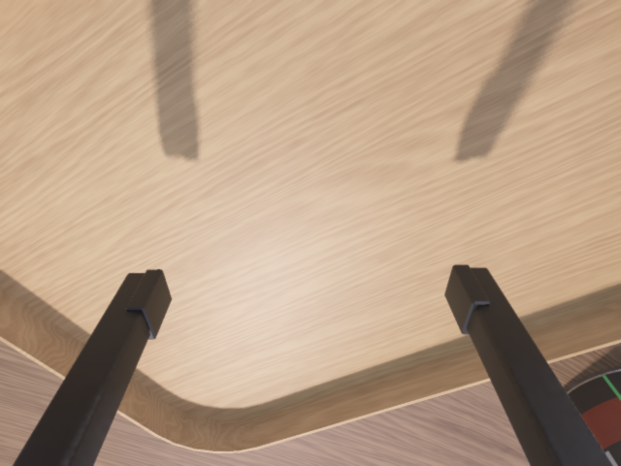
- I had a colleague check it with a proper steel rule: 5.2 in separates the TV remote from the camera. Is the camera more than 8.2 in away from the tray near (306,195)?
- no
